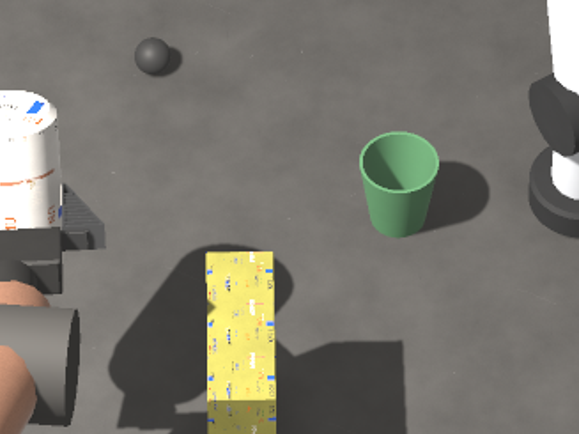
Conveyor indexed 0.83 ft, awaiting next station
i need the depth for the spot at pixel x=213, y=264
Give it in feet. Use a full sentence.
The scene depth at the spot at pixel x=213, y=264 is 12 ft.
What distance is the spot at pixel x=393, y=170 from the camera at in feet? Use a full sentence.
The z-distance from the camera to the spot at pixel x=393, y=170 is 12 ft.
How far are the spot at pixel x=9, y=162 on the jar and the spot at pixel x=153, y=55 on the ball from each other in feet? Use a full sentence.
Taking depth into account, the spot at pixel x=9, y=162 on the jar and the spot at pixel x=153, y=55 on the ball are 2 ft apart.
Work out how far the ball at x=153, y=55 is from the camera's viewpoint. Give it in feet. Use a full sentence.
Seen from the camera, the ball at x=153, y=55 lies at a depth of 13 ft.
